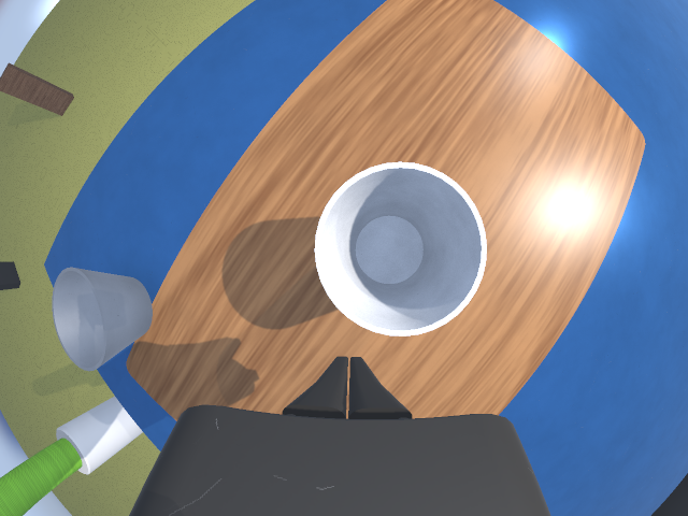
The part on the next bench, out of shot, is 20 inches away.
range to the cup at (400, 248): 8.9 inches
